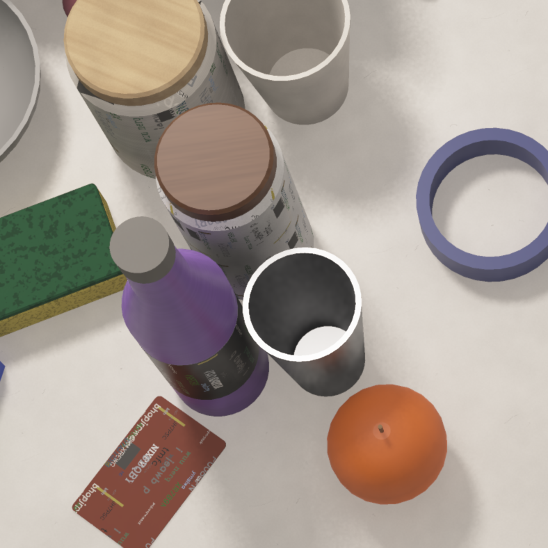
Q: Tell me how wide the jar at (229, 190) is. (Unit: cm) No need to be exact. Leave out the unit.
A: 7
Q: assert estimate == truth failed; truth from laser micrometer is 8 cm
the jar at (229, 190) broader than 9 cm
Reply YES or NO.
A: NO
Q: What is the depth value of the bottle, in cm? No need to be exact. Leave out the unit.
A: 120
